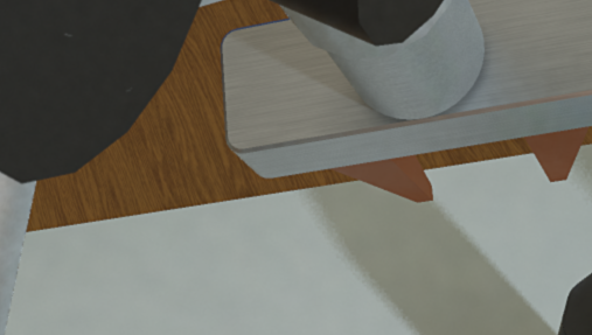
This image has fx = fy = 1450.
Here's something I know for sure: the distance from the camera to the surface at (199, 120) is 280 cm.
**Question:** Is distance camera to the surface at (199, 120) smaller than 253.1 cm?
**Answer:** no

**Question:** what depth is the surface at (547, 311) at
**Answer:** That's 95.6 cm.

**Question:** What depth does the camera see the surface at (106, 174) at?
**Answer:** Depth: 266 cm.

